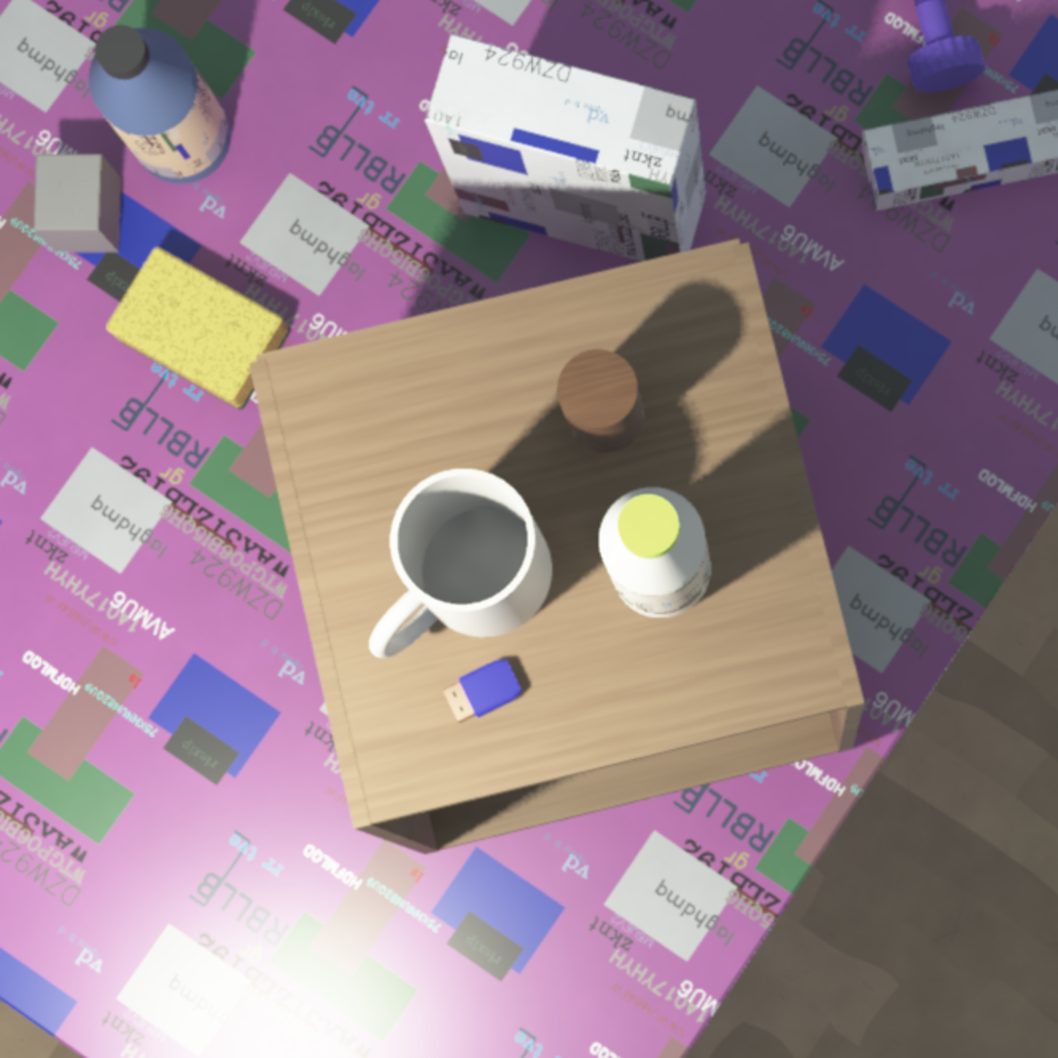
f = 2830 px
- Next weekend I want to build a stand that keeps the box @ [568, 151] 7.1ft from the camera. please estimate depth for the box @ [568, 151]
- It's about 5.4ft away.
